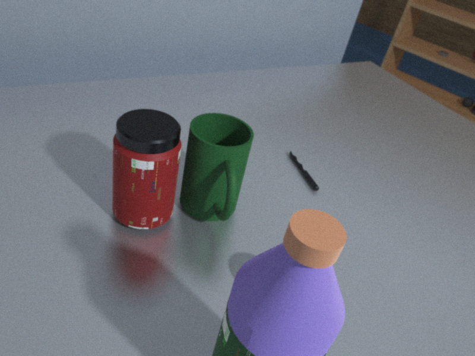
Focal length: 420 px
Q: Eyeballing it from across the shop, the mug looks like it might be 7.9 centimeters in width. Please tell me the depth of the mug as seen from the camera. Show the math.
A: Actual size ≈ 6.4 cm
Edge pixels: (185, 159), (243, 174)
Apparent size = sqrt((243 - 185)^2 + (174 - 159)^2) = 60 px
Distance from the camera = focal length * actual size / apparent size = 420 * 6.4 / 60 = 44.8 cm
